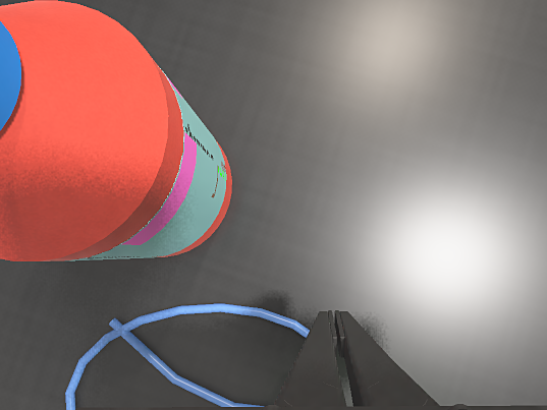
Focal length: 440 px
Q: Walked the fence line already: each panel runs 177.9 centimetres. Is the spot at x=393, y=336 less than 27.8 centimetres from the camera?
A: Yes
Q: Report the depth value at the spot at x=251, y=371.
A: ~18.8 centimetres
